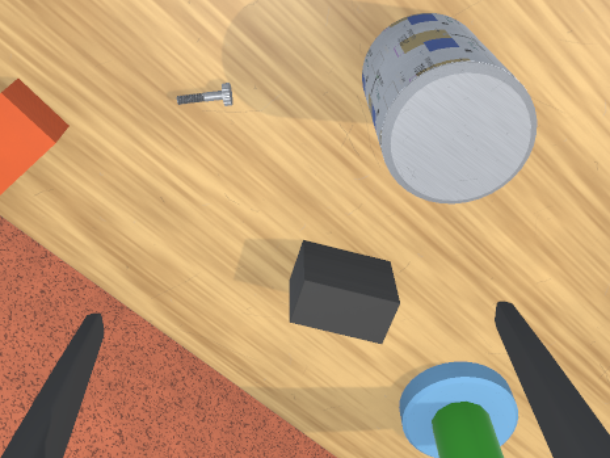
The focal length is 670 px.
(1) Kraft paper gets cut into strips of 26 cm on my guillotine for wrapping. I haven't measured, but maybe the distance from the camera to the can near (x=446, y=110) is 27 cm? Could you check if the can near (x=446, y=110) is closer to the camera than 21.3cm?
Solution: no
